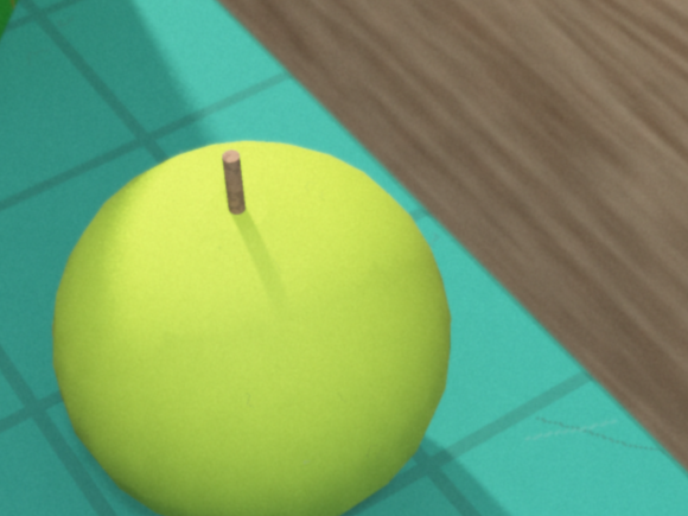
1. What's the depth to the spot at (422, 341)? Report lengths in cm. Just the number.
23.7
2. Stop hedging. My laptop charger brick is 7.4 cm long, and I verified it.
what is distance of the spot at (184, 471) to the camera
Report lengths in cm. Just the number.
23.1
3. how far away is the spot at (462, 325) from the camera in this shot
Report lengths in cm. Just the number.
29
